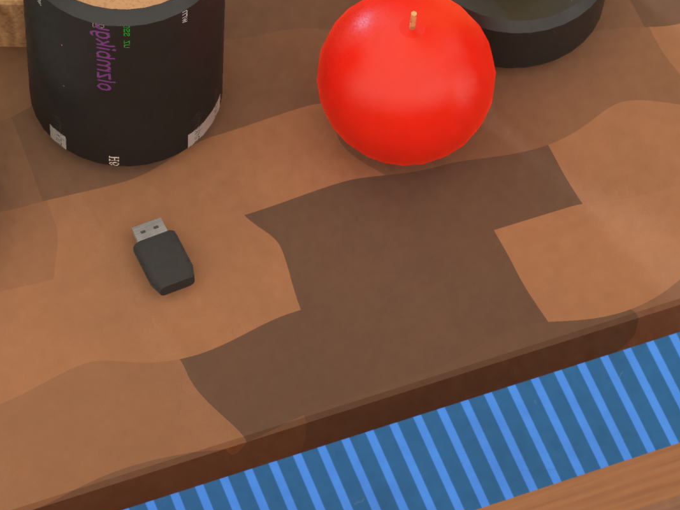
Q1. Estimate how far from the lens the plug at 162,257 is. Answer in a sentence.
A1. In camera coordinates, the plug at 162,257 has a depth of 1.24 meters.

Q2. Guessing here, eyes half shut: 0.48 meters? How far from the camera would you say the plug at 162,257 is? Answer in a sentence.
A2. Relative to the camera, the plug at 162,257 sits at a depth of 1.24 meters.

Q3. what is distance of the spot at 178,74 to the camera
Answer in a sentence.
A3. The z-distance from the camera to the spot at 178,74 is 1.22 meters.

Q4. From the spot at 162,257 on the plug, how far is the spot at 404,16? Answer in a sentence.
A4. A string stretched from the spot at 162,257 on the plug to the spot at 404,16 would measure 0.15 meters.

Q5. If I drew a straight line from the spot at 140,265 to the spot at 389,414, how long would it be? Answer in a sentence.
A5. The distance from the spot at 140,265 to the spot at 389,414 is 0.13 meters.

